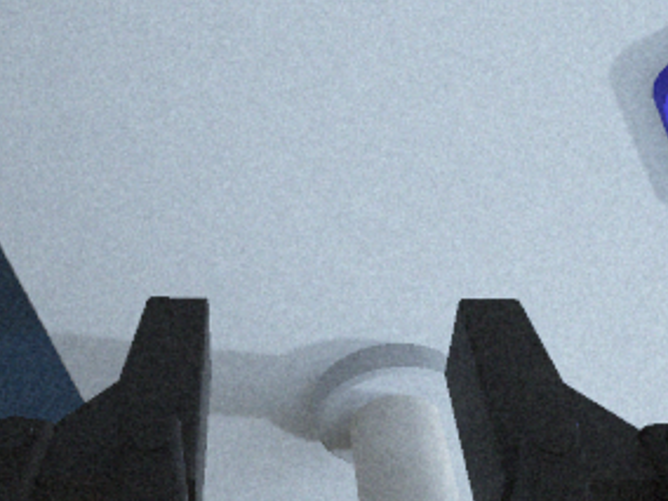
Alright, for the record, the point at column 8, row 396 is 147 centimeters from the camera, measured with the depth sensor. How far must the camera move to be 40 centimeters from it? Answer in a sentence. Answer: Going by the figure you gave, it's 107 centimeters.
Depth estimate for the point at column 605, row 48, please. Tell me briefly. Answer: 30.5 centimeters.
